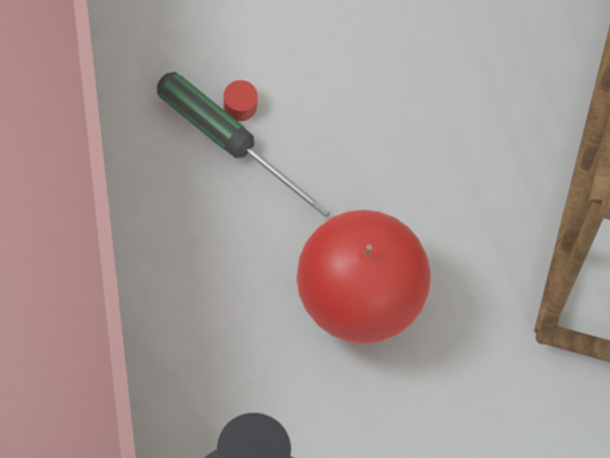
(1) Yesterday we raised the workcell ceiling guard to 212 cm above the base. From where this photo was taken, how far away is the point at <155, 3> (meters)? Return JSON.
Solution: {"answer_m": 1.227}
